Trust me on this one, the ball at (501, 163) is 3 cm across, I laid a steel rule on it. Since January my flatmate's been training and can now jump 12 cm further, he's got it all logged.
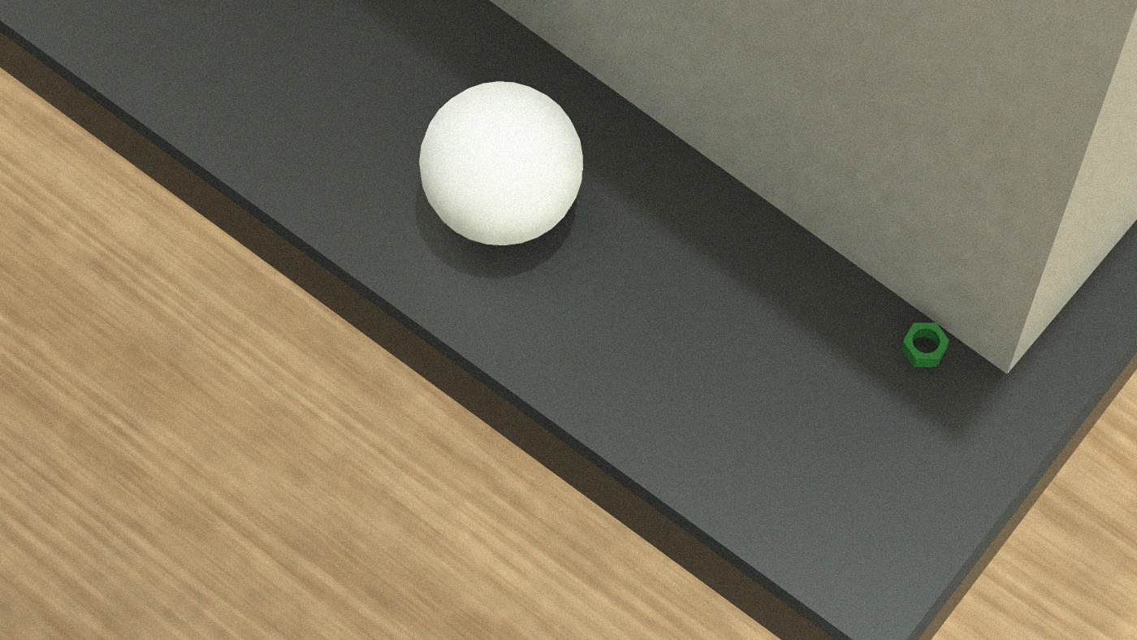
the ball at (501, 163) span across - 3 cm
